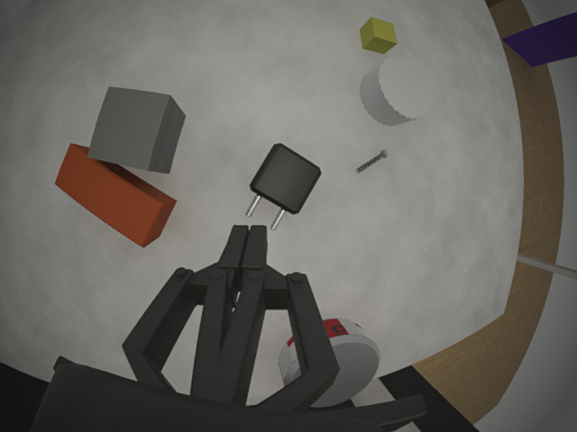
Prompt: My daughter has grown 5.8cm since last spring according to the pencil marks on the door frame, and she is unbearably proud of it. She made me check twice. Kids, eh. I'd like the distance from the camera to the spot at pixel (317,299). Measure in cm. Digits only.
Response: 18.6

